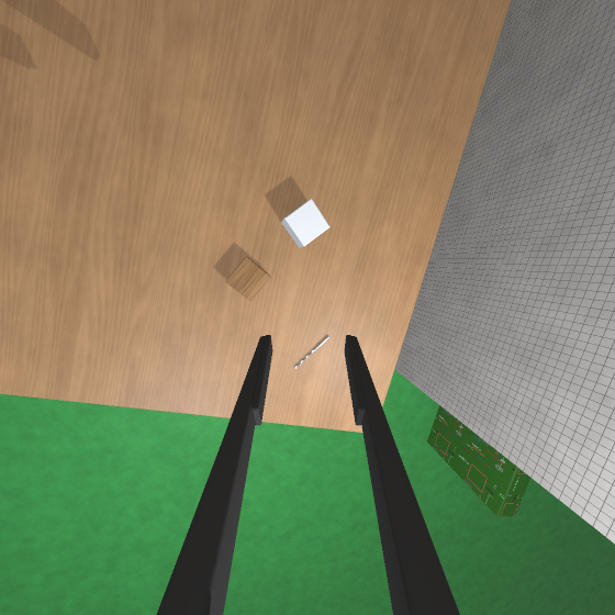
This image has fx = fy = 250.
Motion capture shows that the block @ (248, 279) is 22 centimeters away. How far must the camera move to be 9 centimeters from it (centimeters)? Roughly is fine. 13 centimeters
